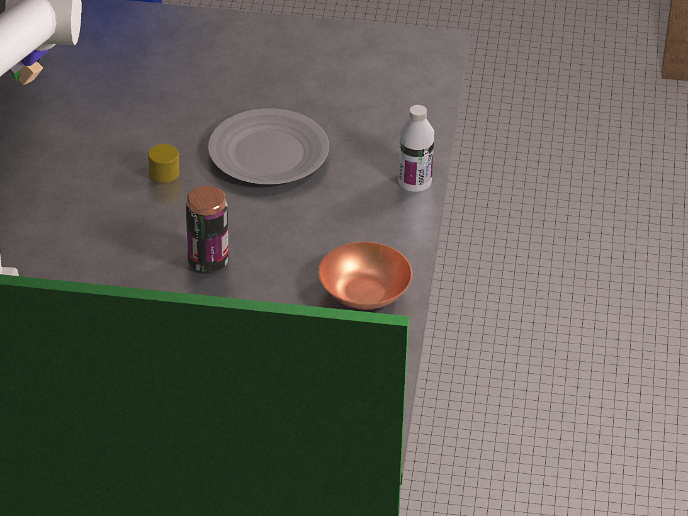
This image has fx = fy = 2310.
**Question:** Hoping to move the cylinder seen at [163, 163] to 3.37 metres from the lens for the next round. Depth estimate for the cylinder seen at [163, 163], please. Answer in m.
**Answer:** Around 4.08 metres

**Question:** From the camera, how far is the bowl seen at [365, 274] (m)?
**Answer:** Around 3.92 metres

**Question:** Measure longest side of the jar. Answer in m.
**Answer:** Around 0.15 metres

